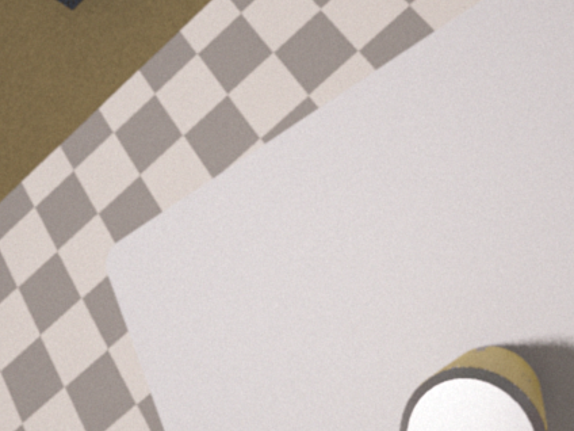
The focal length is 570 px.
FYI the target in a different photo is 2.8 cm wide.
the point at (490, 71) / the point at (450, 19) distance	4.7 cm.
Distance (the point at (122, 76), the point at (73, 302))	131 cm.
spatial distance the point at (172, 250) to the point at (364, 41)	20.4 cm.
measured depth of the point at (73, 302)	45.2 cm.
